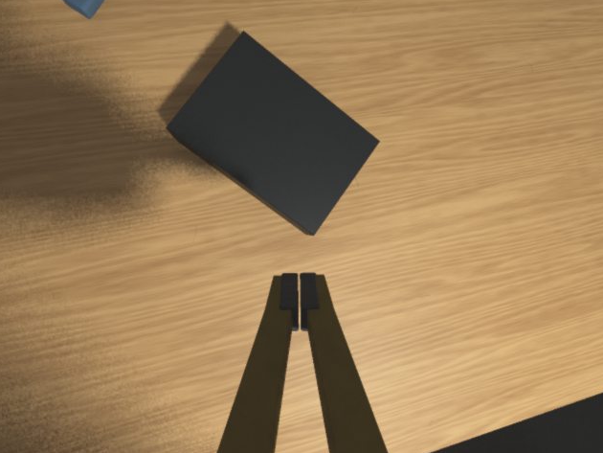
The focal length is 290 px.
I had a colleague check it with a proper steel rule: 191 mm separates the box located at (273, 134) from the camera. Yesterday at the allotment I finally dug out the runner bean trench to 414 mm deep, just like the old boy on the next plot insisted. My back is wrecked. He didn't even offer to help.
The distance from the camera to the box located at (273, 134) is 191 mm.
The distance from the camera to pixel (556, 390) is 262 mm.
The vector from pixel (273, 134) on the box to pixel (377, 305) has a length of 154 mm.
